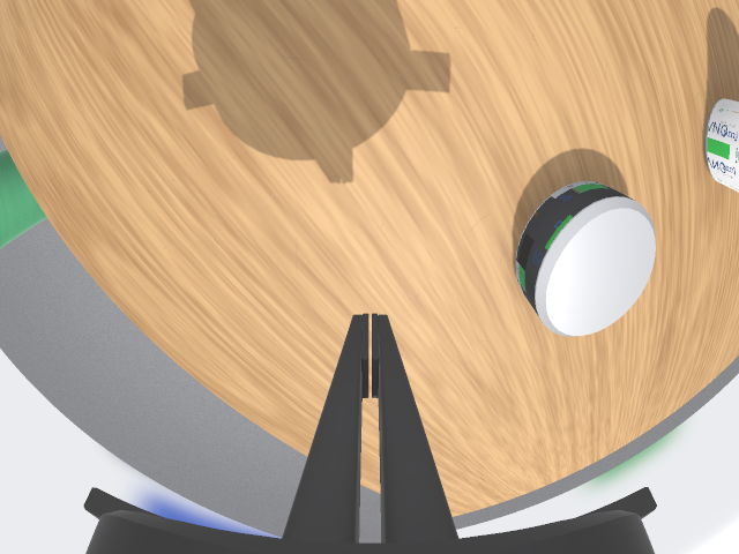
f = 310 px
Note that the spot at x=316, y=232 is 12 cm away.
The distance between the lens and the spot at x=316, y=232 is 12 cm.
